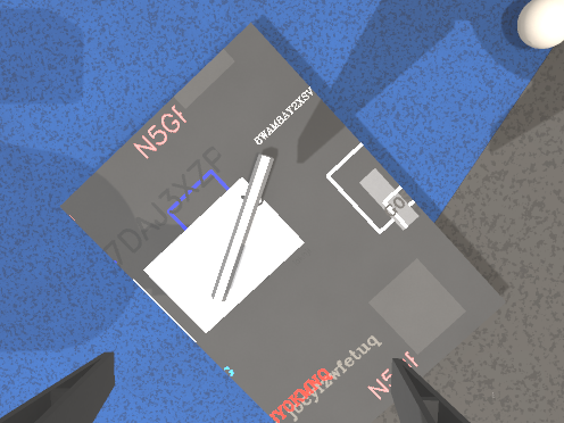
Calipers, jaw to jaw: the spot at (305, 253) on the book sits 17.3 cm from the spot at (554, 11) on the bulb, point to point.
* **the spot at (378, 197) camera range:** 27.2 cm.
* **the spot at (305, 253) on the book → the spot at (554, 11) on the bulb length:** 17.3 cm.
